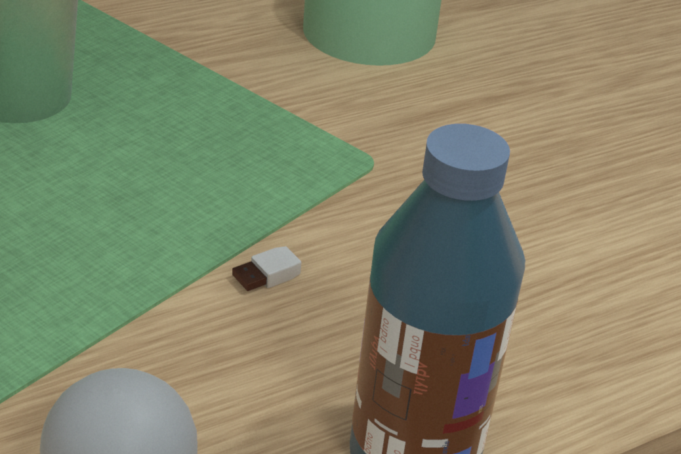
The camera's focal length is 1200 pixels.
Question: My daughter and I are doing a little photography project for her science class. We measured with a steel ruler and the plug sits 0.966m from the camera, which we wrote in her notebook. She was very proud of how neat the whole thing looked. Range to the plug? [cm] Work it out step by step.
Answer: Distance = 96.6 cm (your figure)
So the depth is 96.6 cm.
